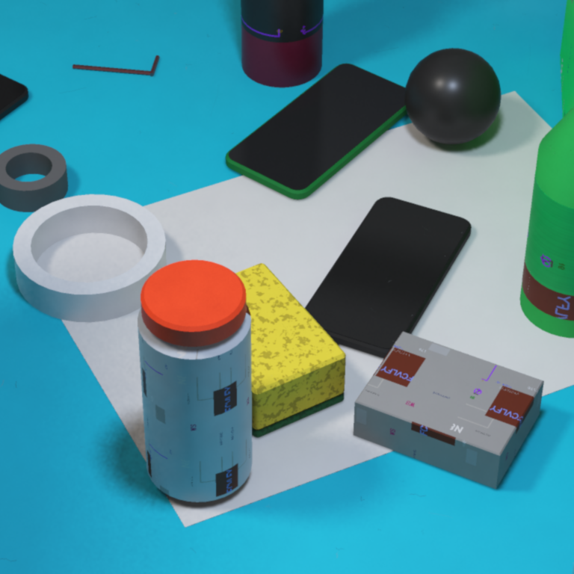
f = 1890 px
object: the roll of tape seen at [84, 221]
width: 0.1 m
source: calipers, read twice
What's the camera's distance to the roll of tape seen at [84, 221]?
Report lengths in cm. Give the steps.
True size = 10.0 cm, as given
Opposite edges: (15, 265), (165, 251)
Size in pixels = sqrt((165 - 15)^2 + (265 - 251)^2) = 151 px
Depth = focal length * true size / size in pixels = 1890 * 10.0 / 151 = 125.2 cm
